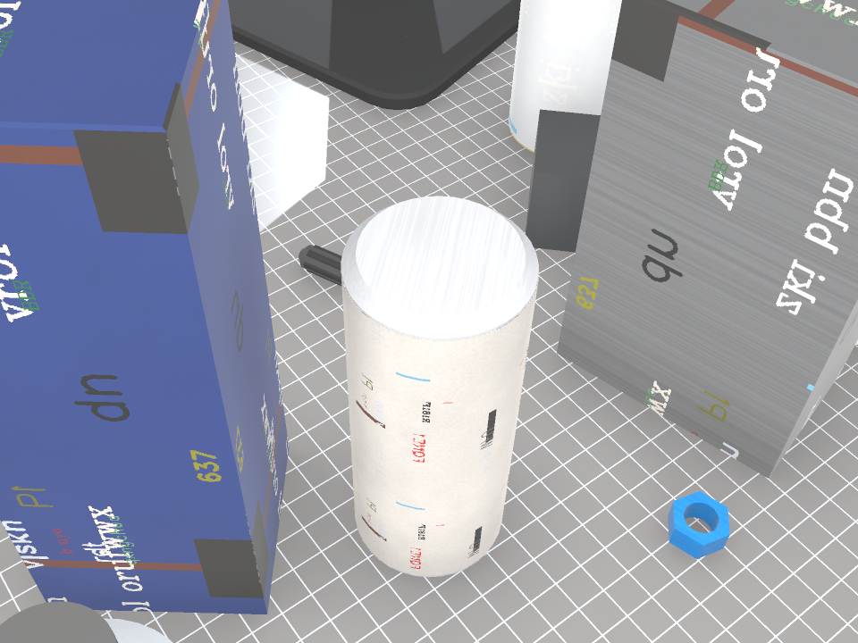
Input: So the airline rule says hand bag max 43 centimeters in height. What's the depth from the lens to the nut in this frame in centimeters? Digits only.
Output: 36.9
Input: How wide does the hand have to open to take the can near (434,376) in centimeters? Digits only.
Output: 5.1
